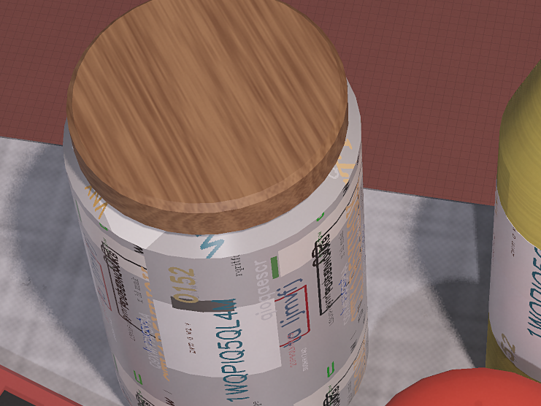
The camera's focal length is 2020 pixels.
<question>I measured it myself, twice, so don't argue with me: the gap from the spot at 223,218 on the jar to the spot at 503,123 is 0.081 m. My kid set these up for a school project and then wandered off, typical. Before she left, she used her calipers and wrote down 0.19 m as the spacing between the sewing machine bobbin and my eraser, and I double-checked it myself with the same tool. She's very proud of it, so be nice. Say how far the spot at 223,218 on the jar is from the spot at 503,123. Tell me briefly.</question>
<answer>I get 0.081 m.</answer>
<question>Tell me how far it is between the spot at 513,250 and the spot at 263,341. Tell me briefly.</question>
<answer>0.075 m</answer>
